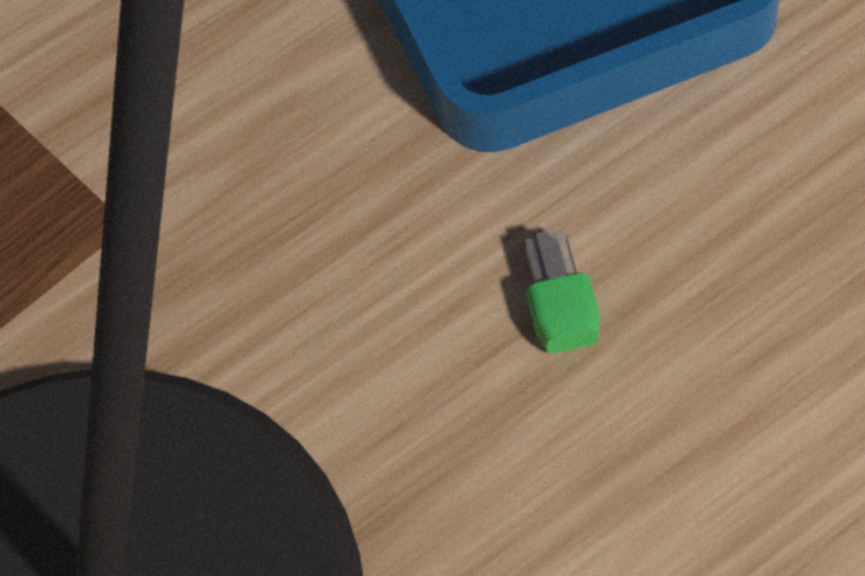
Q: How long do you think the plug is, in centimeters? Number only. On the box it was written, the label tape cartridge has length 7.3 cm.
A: 3.4
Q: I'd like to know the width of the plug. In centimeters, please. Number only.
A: 1.8
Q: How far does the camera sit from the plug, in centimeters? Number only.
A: 81
